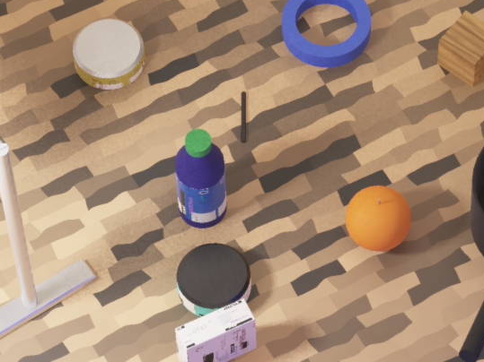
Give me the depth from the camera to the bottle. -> I'd say 3.14 metres.
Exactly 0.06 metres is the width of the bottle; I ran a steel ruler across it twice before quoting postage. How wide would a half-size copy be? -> Going by the figure you gave, it's 0.03 metres.
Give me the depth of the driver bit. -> 3.57 metres from the camera.
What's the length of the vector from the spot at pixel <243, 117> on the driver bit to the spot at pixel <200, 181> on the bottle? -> Straight line: 0.2 metres.
